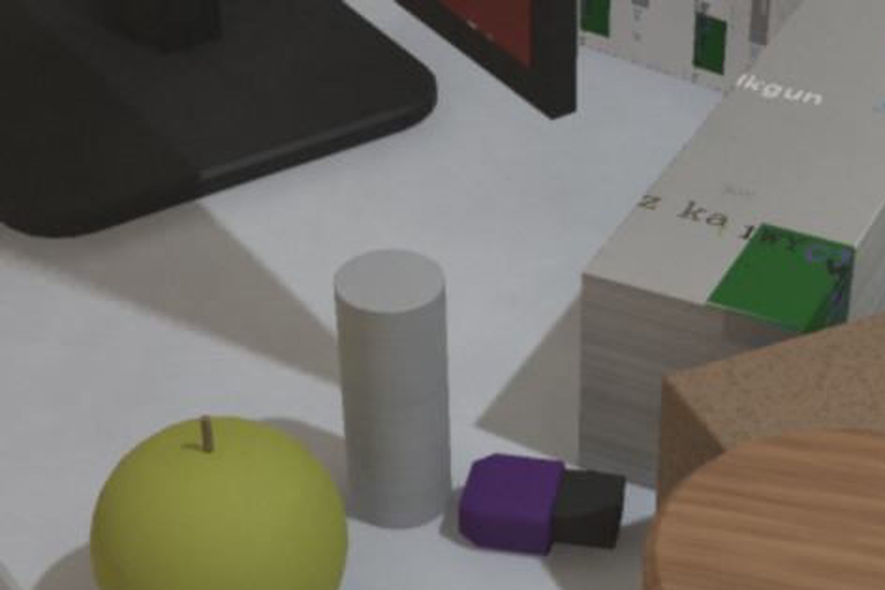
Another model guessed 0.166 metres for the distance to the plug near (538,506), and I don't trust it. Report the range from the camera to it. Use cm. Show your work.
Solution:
Physical size ≈ 4.4 cm
Opposite edges: (461, 497), (620, 516)
Size in pixels = sqrt((620 - 461)^2 + (516 - 497)^2) = 160 px
Focal length ≈ 2110 px
Depth = focal length * physical size / size in pixels = 2110 * 4.4 / 160 = 58.0 cm
